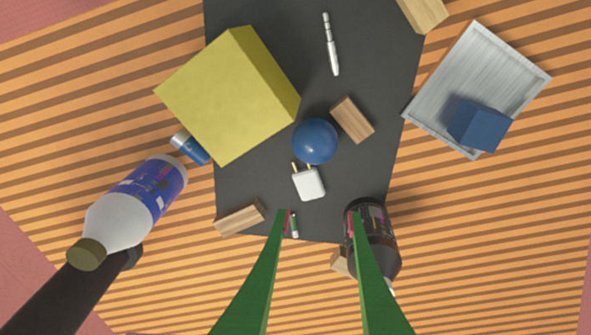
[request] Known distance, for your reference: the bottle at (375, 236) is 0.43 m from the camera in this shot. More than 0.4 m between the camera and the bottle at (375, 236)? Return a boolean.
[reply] true
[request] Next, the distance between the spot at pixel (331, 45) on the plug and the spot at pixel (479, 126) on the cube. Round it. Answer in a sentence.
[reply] I get 0.23 m.
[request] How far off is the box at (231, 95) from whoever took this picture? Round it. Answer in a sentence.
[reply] It's 0.35 m away.
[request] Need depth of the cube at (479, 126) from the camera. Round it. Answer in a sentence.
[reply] The depth is 0.39 m.
